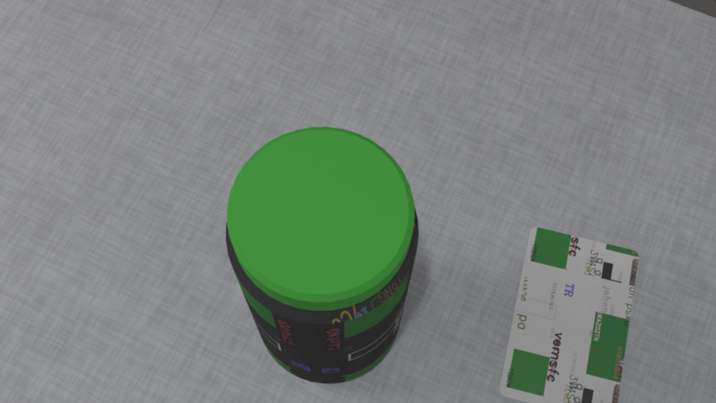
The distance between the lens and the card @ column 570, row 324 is 0.419 meters.
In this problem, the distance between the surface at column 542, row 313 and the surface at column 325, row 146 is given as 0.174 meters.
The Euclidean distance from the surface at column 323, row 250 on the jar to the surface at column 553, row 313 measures 0.176 meters.
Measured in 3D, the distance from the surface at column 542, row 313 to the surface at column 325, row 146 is 0.174 meters.
